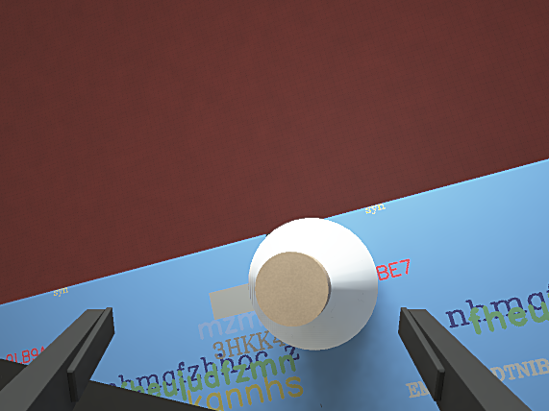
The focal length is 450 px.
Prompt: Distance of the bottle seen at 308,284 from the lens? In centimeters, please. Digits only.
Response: 18.1

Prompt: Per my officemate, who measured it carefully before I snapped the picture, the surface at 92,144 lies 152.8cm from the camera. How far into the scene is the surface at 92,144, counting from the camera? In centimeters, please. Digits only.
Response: 152.8

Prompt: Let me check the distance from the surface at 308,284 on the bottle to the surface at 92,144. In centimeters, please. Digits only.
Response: 150.9

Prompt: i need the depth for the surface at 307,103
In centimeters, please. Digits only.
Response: 138.7

